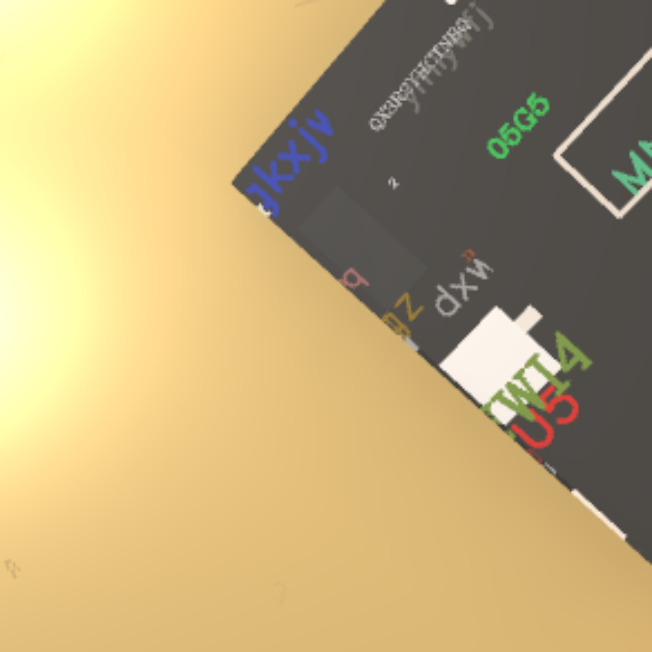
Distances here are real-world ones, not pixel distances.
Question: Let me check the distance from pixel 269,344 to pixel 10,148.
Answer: 2.6 inches

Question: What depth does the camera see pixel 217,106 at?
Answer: 7.2 inches

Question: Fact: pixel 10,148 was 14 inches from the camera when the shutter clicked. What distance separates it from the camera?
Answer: 14 inches

